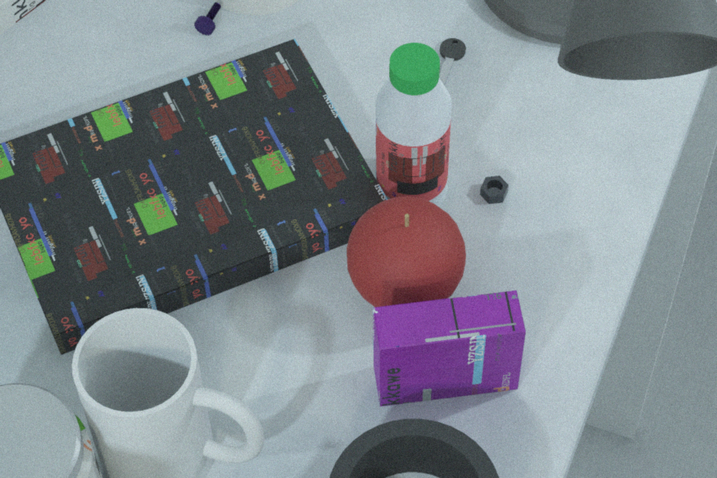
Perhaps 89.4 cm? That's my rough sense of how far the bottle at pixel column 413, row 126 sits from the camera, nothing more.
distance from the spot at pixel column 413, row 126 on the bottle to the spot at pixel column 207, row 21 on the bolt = 22.3 cm.
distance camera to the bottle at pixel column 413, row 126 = 99 cm.
